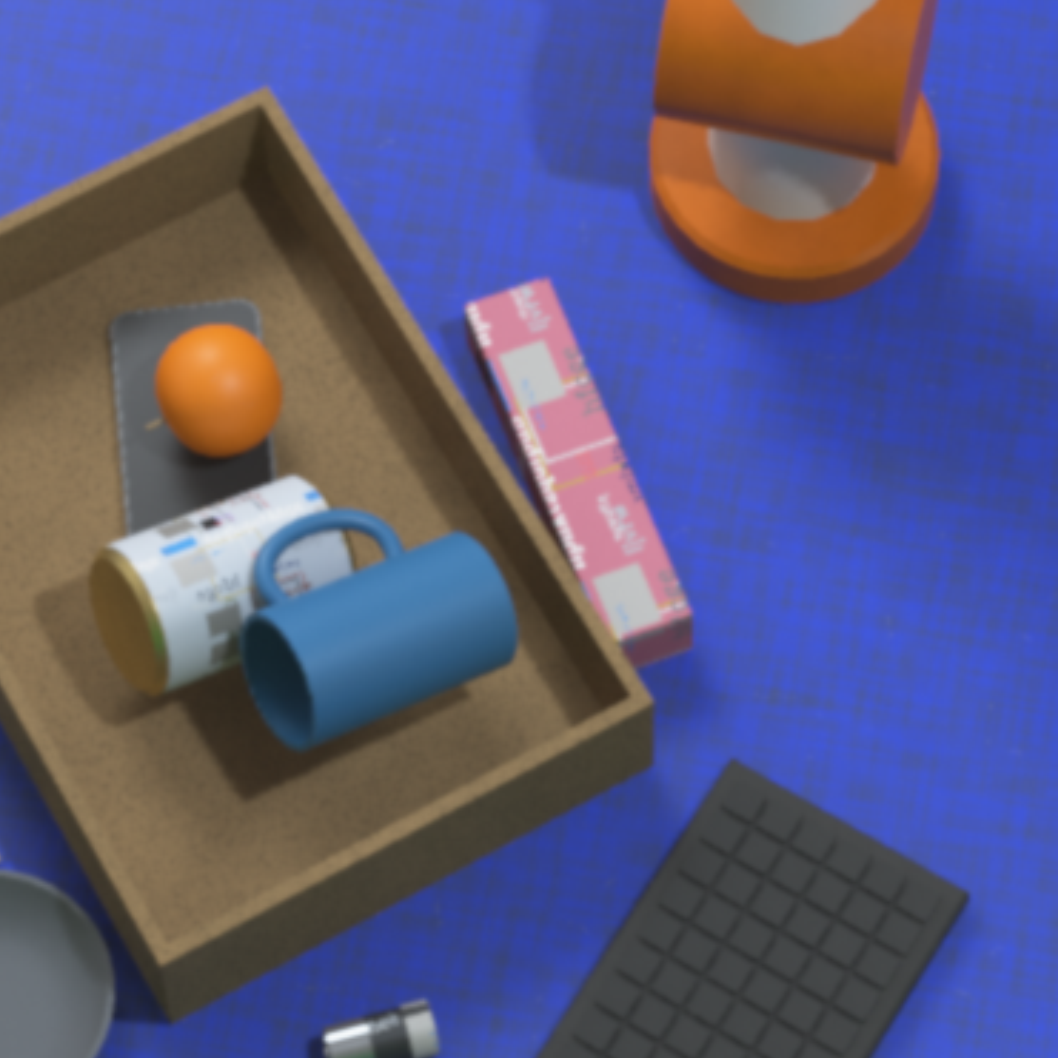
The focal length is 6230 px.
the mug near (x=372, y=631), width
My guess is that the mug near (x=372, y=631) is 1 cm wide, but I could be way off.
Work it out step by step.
Depth ≈ 291.3 cm
Endpoints: (243, 658), (488, 556)
Span in pixels = √((488 − 243)² + (658 − 556)²) = 265 px
True span = depth × span in pixels / focal length = 291.3 × 265 / 6230 = 12.4 cm
